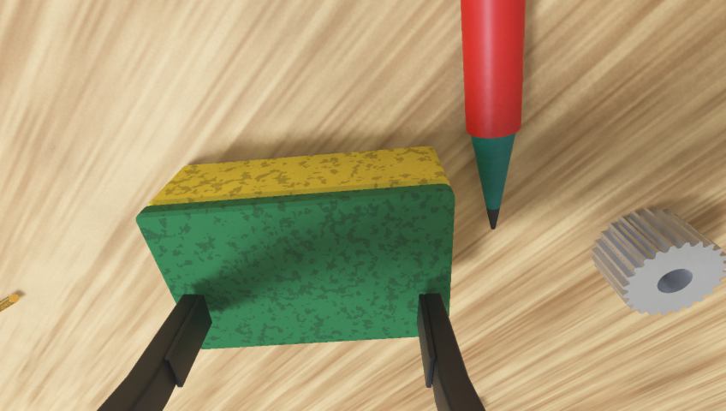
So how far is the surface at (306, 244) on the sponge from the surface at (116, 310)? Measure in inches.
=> 5
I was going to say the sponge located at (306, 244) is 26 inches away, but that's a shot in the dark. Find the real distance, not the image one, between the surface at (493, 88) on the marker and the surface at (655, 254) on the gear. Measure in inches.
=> 3
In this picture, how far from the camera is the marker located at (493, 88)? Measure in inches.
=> 4
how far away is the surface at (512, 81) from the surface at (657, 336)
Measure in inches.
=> 6
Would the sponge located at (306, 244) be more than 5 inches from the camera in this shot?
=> No
